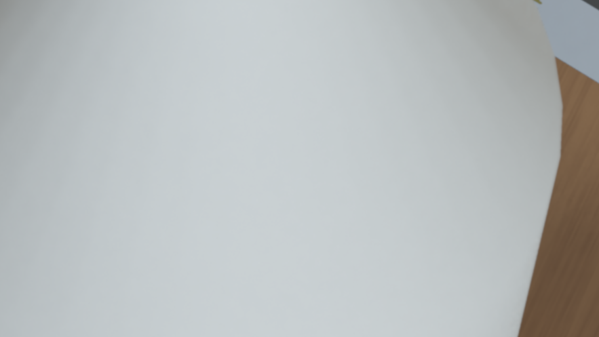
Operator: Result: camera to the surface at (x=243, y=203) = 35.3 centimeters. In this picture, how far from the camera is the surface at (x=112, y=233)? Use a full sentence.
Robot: Relative to the camera, the surface at (x=112, y=233) sits at a depth of 36 centimeters.
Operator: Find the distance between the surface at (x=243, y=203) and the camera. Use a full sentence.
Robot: The camera is separated from the surface at (x=243, y=203) by 35.3 centimeters.
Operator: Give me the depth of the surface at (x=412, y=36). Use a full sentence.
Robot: The surface at (x=412, y=36) has a depth from the camera of 35.4 centimeters.
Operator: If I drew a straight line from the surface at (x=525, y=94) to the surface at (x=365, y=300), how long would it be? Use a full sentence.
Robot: As the crow flies, the surface at (x=525, y=94) to the surface at (x=365, y=300) is 4.6 centimeters.
